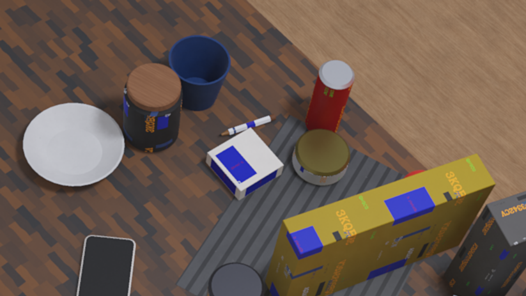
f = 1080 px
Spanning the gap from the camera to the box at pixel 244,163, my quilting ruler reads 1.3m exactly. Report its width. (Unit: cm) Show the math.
Depth ≈ 130.0 cm (your figure)
Endpoints: (223, 181), (265, 145)
Apparent size = √((265 - 223)² + (181 - 145)²) = 55 px
Physical size = depth × apparent size / focal length = 130.0 × 55 / 1080 = 6.6 cm
